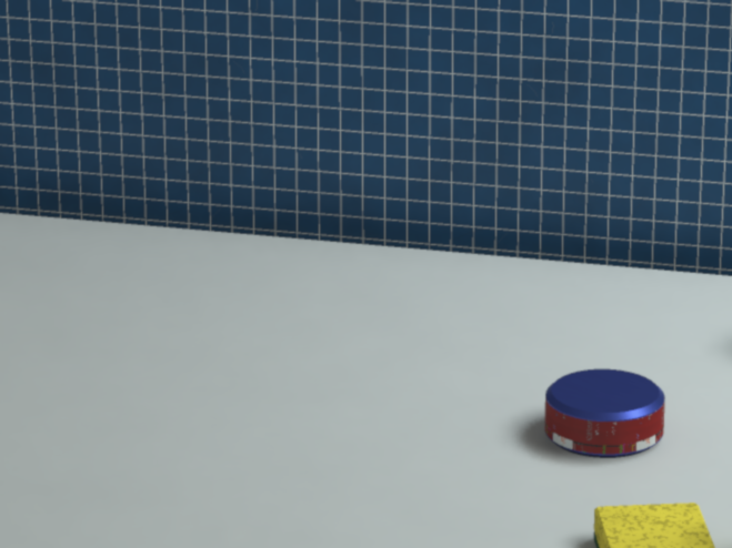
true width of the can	8 centimeters
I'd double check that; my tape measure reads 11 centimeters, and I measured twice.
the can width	11 centimeters
